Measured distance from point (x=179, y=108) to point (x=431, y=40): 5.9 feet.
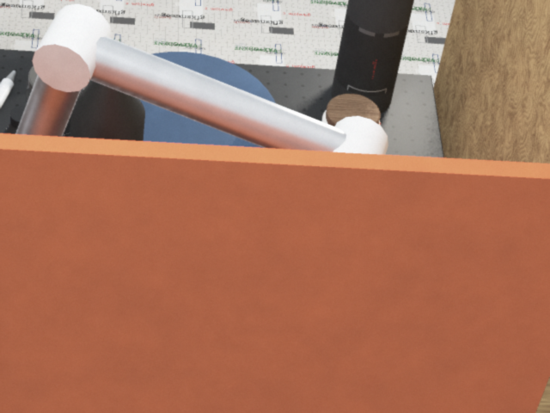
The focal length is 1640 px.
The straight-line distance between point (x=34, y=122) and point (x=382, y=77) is 2.2 feet.
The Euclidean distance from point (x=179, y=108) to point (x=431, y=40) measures 5.9 feet.
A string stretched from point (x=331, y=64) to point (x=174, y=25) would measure 1.1 feet.
